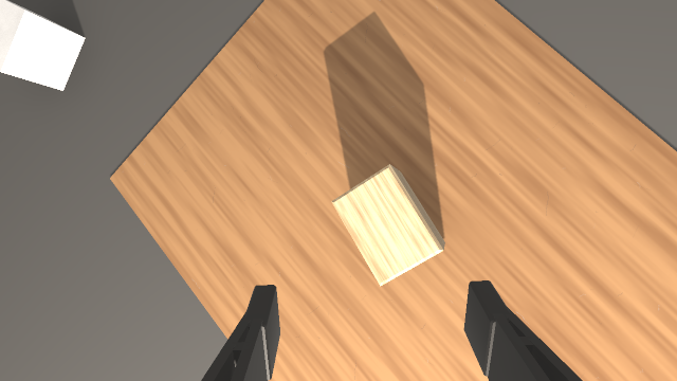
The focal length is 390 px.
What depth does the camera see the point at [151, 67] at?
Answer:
0.301 meters
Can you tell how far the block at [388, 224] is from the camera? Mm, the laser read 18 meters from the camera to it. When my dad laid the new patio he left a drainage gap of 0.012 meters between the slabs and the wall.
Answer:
That 18 meters doesn't fit this picture. I'd estimate 0.196 meters.
